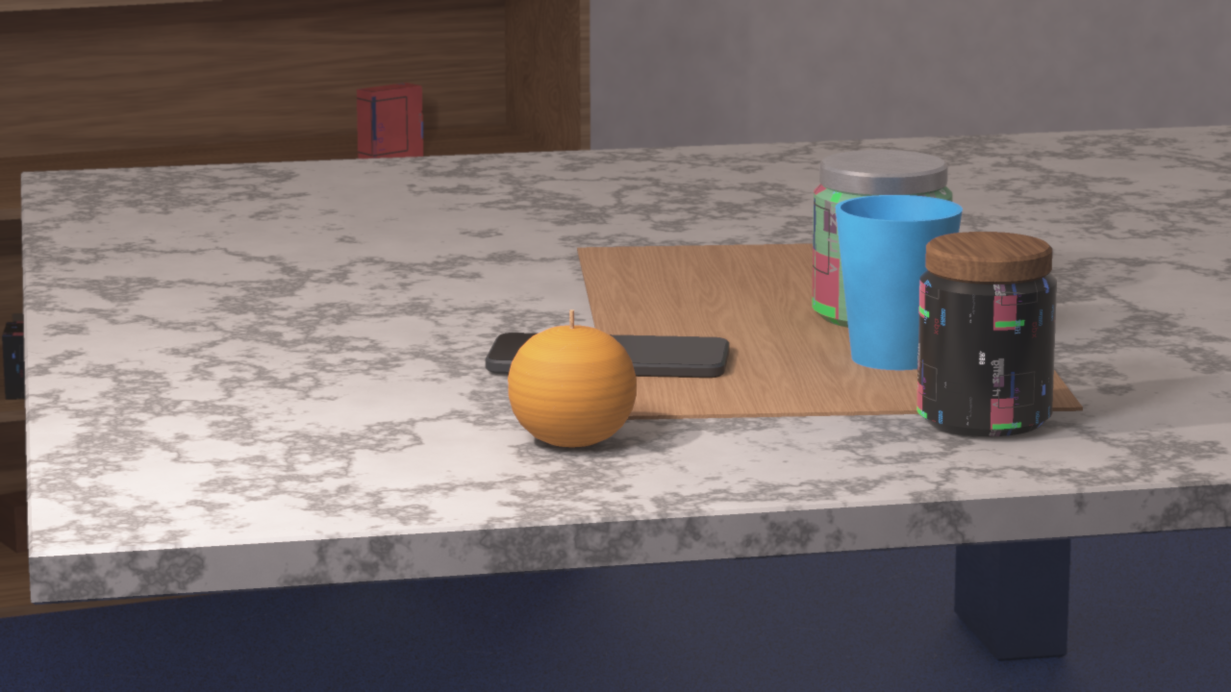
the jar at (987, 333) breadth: 0.07 m.
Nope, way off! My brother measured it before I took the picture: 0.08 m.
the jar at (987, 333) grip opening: 0.08 m.
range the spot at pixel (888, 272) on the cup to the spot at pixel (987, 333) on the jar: 0.16 m.
